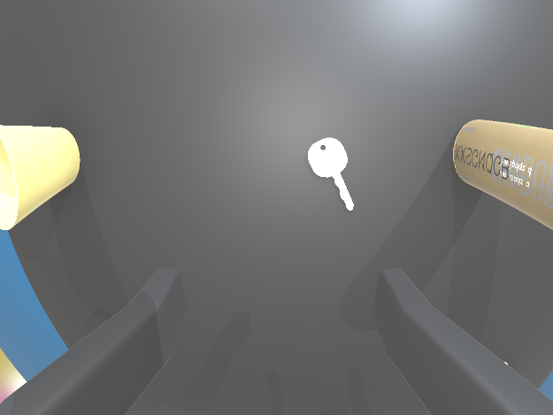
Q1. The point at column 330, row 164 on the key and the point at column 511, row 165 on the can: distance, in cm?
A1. 11.8 cm.

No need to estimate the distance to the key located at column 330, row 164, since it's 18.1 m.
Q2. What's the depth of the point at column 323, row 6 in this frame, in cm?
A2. 14.7 cm.

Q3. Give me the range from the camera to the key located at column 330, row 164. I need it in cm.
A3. 18.1 m can't be right. It looks like about 18.1 cm.

